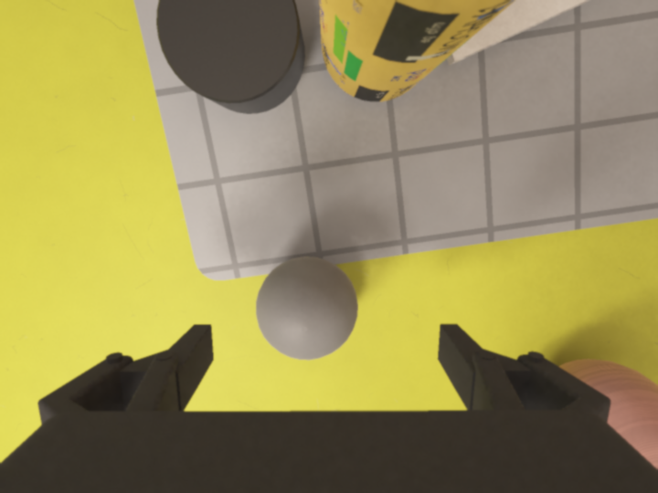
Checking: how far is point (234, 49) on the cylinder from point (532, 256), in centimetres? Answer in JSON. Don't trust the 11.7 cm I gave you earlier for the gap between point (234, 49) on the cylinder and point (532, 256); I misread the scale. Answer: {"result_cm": 18.2}
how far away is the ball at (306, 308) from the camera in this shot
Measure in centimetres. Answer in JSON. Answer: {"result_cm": 16.4}
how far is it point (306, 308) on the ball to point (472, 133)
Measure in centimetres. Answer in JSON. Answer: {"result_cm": 12.2}
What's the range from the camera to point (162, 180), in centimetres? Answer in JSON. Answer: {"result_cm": 20.1}
